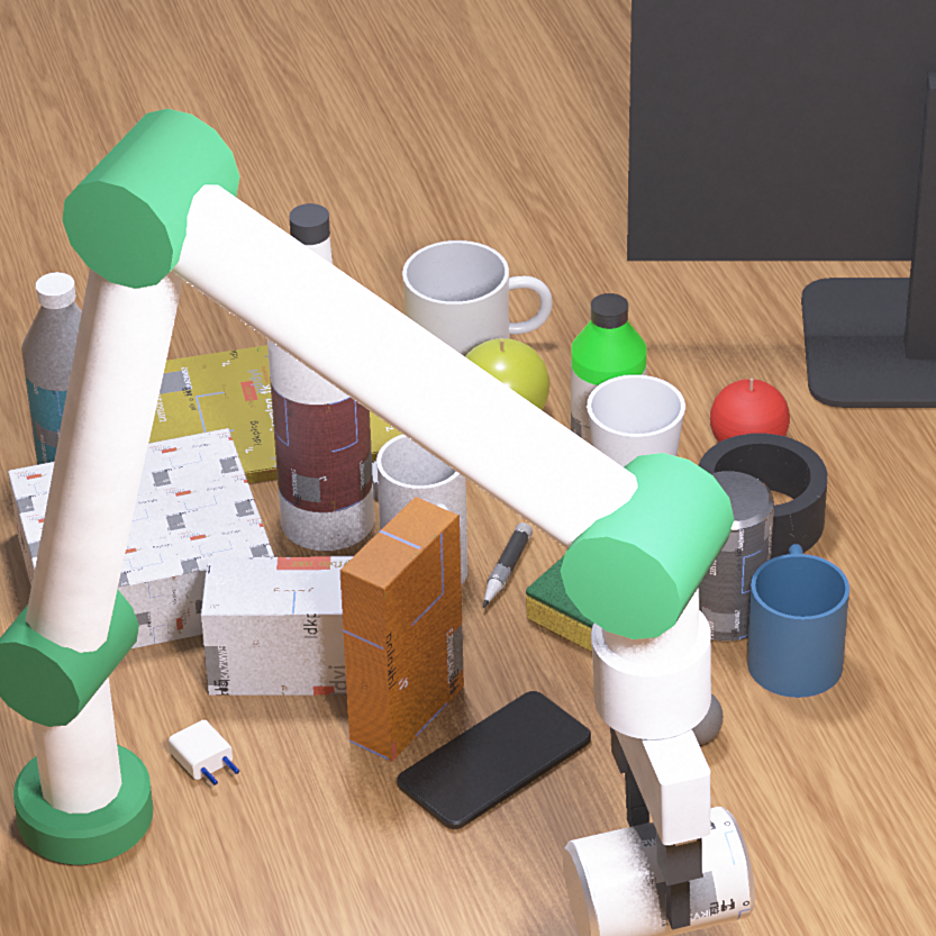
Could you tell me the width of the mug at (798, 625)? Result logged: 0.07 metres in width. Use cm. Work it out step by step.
True span = 7.0 cm (given)
Answer: 7.0 cm
